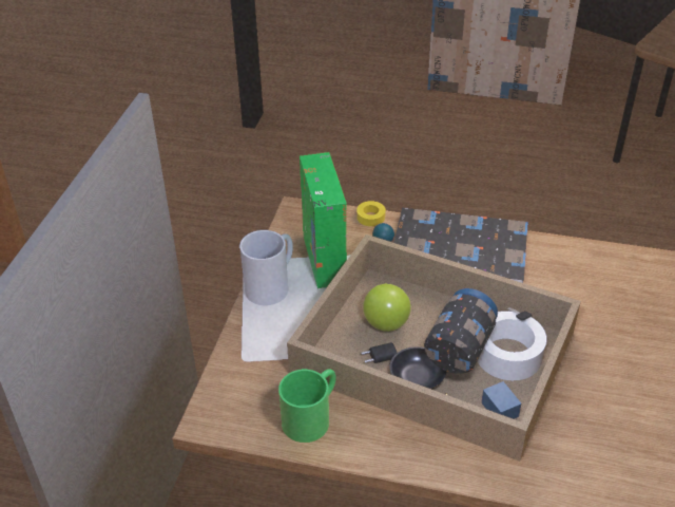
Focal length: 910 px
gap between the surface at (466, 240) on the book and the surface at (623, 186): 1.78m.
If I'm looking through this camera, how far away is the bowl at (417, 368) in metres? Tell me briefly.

1.6m.

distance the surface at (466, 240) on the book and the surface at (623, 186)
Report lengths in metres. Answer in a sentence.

I get 1.78m.

